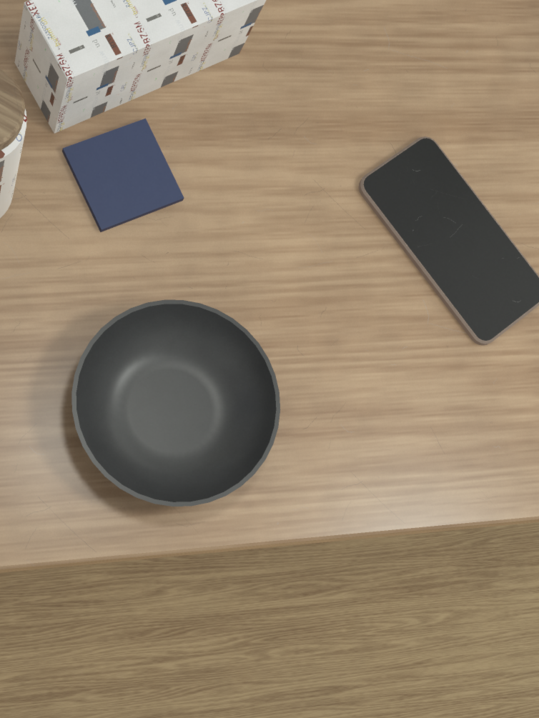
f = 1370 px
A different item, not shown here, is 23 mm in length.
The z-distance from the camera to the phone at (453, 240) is 1049 mm.
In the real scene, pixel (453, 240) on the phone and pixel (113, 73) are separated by 289 mm, point to point.
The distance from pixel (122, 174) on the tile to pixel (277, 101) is 140 mm.
